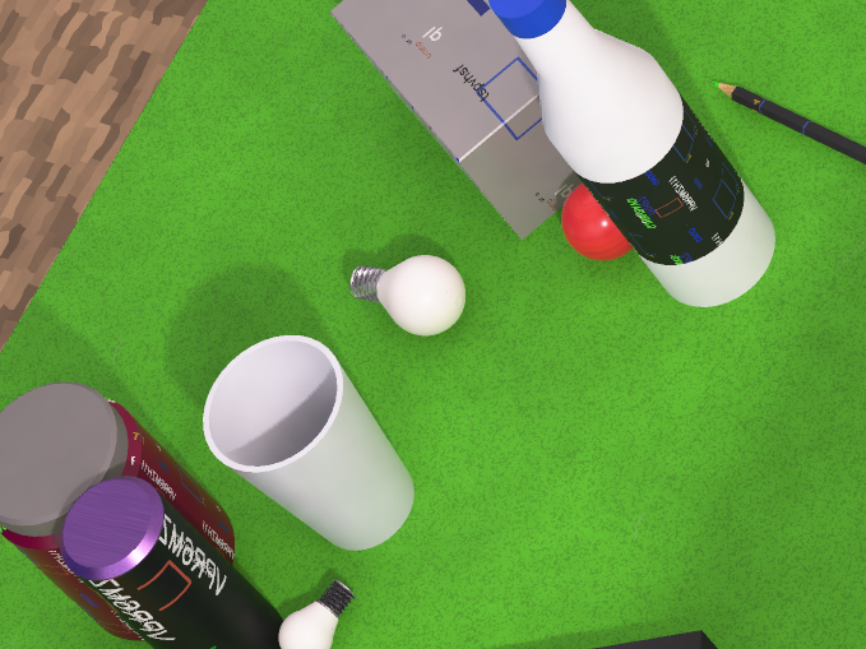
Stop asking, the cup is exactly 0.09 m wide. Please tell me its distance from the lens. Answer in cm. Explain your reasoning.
Physical size = 9.0 cm (given)
Edges: (274, 499), (355, 389)
Size in the image = sqrt((355 - 274)**2 + (499 - 389)**2) = 137 px
Focal length ~ 5010 px
Depth = focal length * physical size / size in the image = 5010 * 9.0 / 137 = 329.1 cm
